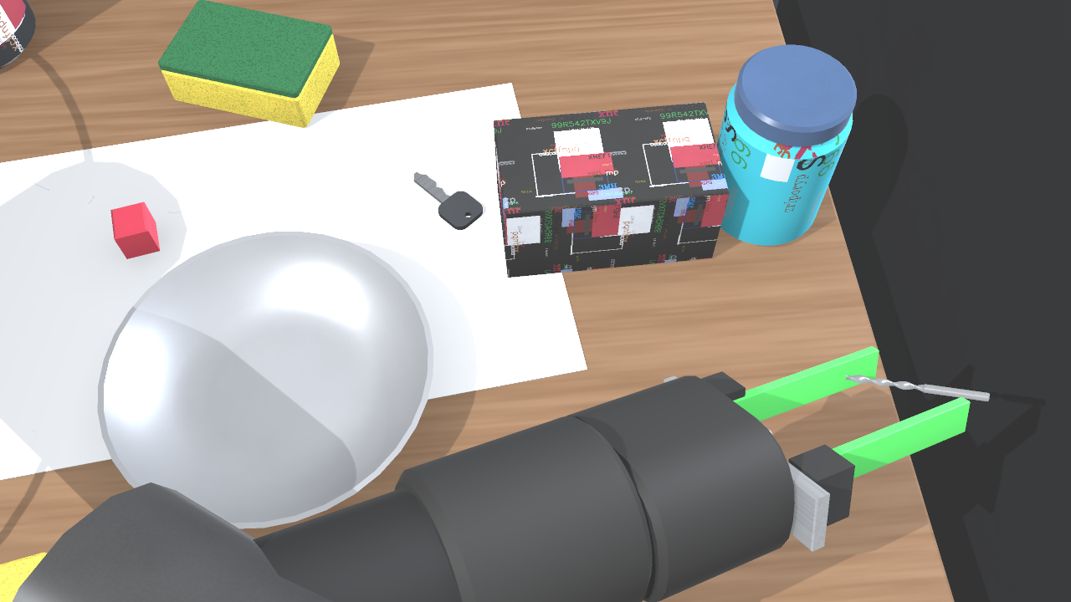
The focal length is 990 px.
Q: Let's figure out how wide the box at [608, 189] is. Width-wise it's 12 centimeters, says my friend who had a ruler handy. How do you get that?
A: True size = 12.0 cm (your figure)
So the width is 12.0 cm.
